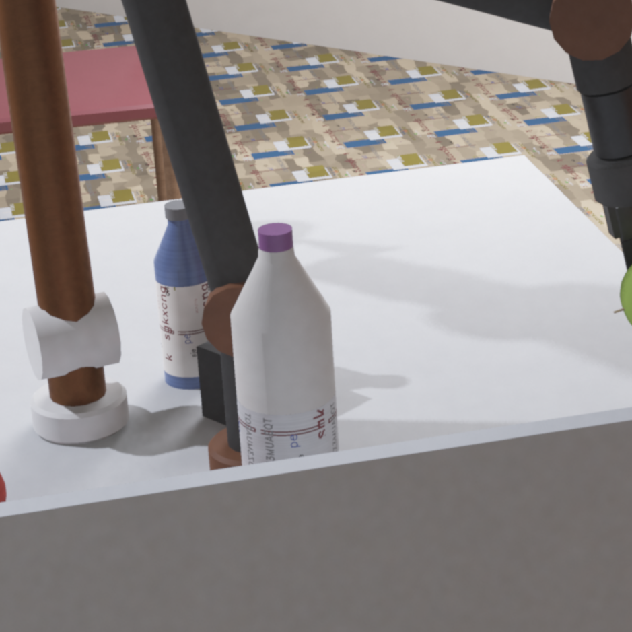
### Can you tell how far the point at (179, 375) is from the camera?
About 6.8 feet

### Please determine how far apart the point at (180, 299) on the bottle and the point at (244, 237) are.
About 0.9 feet

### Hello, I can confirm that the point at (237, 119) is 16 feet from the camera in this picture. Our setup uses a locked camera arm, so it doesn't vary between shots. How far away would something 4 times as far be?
64 feet

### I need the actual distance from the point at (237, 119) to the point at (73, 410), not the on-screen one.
About 9.8 feet

